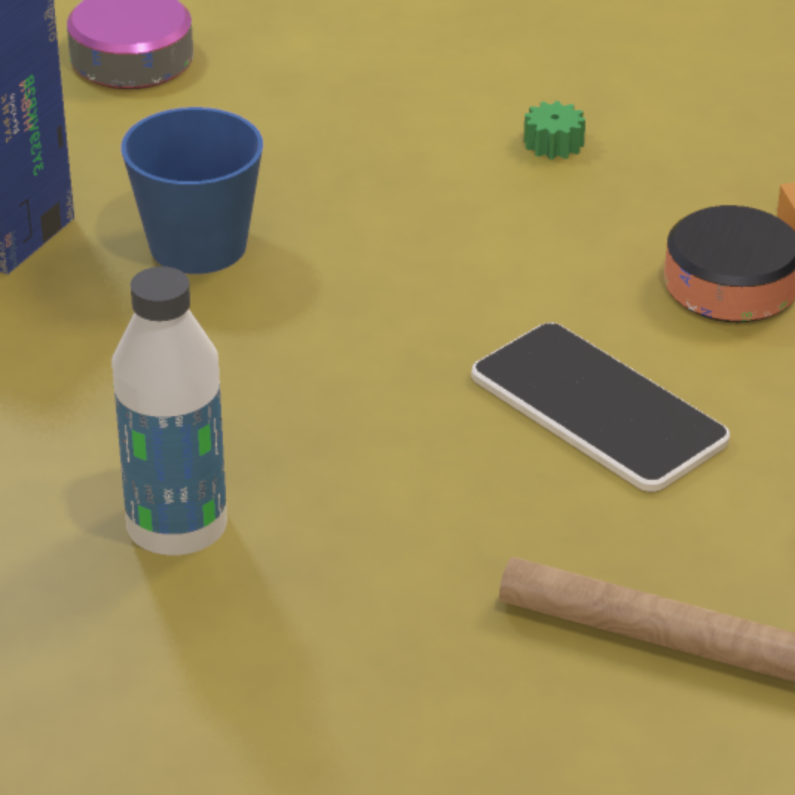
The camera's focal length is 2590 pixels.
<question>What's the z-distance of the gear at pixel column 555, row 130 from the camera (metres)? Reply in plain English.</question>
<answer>Along the camera's viewing axis, the gear at pixel column 555, row 130 is 1.72 m out.</answer>
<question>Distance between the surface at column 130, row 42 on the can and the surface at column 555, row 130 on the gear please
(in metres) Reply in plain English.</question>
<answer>A straight line from the surface at column 130, row 42 on the can to the surface at column 555, row 130 on the gear would be 0.3 m long.</answer>
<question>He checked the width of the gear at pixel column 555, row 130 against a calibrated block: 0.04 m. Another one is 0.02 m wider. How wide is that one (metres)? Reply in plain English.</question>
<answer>Going by the figure you gave, it's 0.06 m.</answer>
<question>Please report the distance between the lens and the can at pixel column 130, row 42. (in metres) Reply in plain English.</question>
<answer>In camera coordinates, the can at pixel column 130, row 42 has a depth of 1.72 m.</answer>
